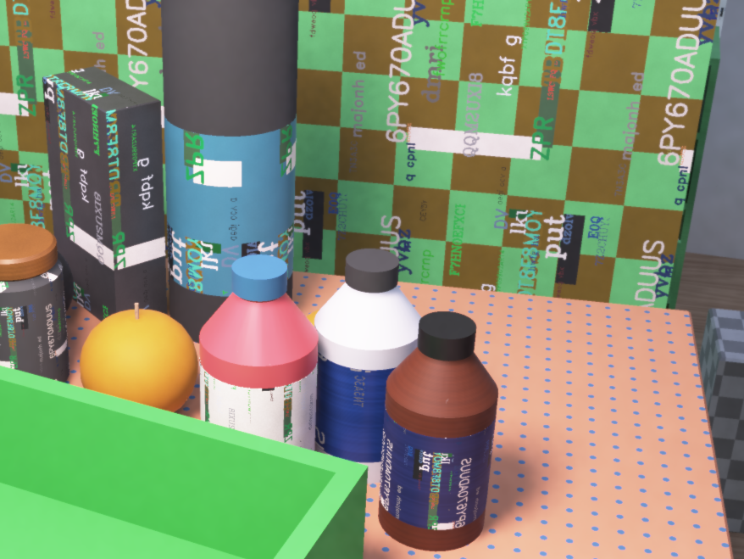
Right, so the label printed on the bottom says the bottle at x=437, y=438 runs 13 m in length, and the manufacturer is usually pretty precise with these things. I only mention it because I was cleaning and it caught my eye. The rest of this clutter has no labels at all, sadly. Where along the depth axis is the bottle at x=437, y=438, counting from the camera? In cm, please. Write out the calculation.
13 m can't be right, so I'll go by the picture.
Physical size ≈ 13.3 cm
Edge pixels: (429, 551), (448, 311)
Size in the image = √((448 - 429)² + (551 - 311)²) = 241 px
Focal length ≈ 1310 px
Distance = focal length · physical size / size in the image = 1310 · 13.3 / 241 = 72.3 cm
